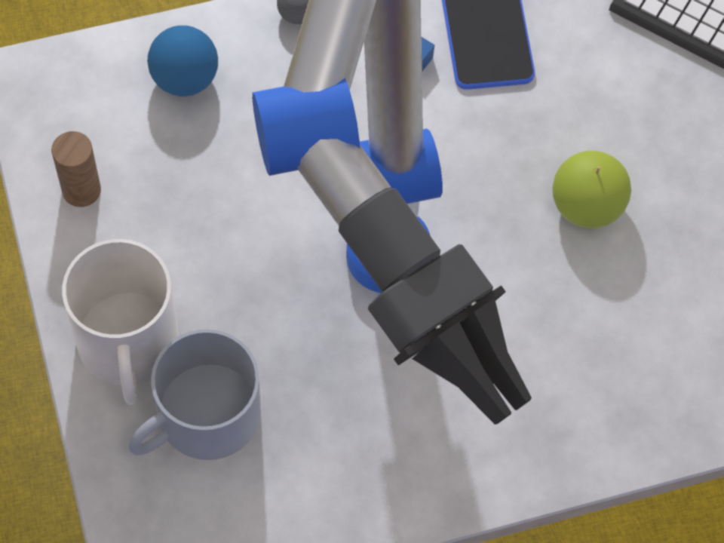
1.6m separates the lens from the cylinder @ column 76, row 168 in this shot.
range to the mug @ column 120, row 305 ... 1.6m
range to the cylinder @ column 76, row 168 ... 1.6m
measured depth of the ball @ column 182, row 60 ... 1.7m
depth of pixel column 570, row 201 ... 1.6m
